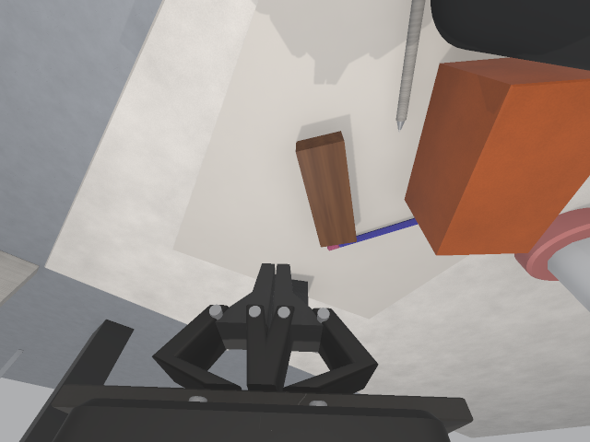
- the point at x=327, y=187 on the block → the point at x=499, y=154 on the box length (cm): 11
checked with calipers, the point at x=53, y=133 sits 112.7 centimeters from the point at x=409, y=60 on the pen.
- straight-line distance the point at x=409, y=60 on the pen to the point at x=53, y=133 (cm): 112.7
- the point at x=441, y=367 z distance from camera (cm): 45.7
